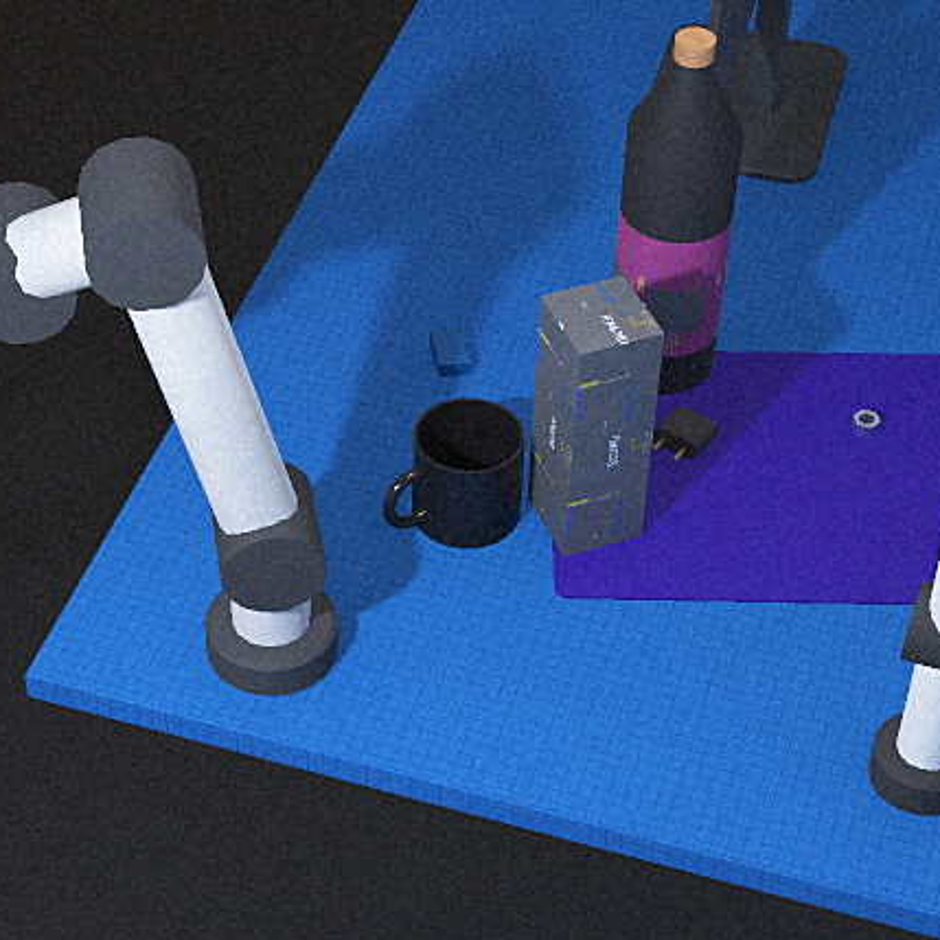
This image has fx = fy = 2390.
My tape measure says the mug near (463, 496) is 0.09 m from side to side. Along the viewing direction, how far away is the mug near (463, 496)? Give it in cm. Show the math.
Real span ≈ 9.0 cm (as stated)
Opposite edges: (413, 454), (521, 492)
Span in pixels = √((521 − 413)² + (492 − 454)²) = 114 px
Depth = focal length × real span ÷ span in pixels = 2390 × 9.0 ÷ 114 = 188.7 cm
